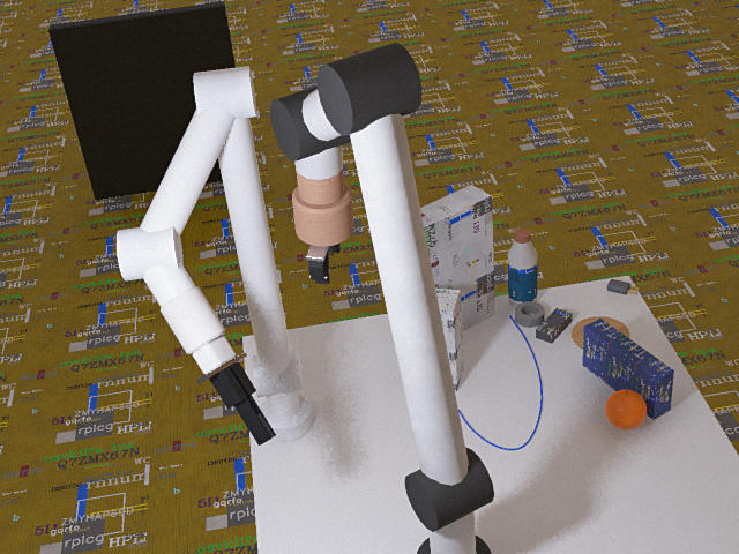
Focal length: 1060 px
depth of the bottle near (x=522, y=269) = 6.4 ft
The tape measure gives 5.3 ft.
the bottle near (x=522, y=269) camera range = 5.3 ft
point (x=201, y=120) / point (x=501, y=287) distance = 5.1 ft
